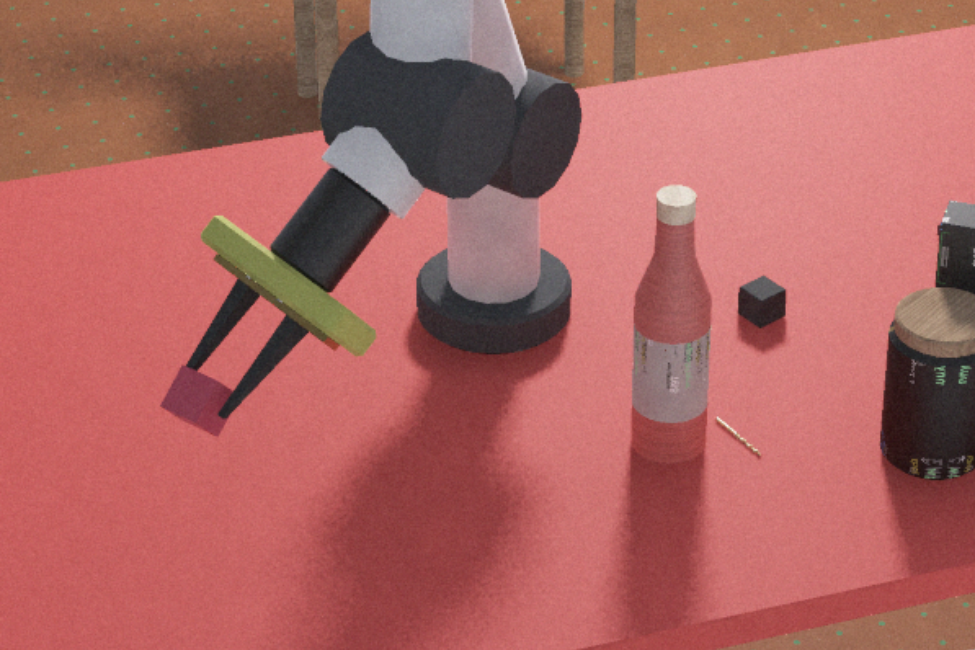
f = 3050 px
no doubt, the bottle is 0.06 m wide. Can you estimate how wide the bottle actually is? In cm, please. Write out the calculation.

True size = 6.0 cm (from the question)
Answer: 6.0 cm
